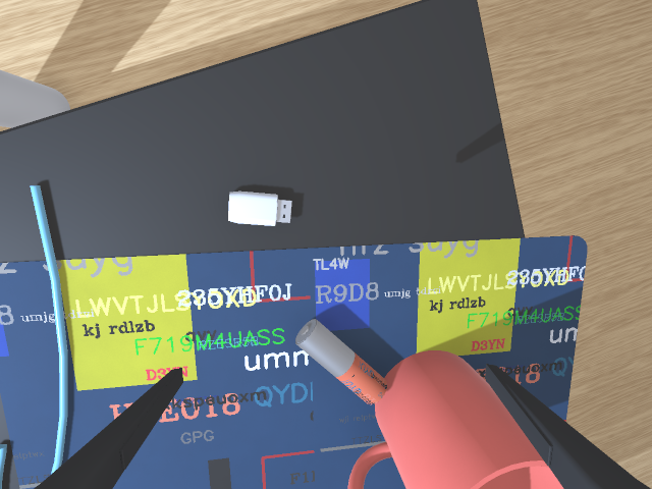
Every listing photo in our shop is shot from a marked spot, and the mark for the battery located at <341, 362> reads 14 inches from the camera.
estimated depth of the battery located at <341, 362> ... 14 inches
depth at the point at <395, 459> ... 13.4 inches
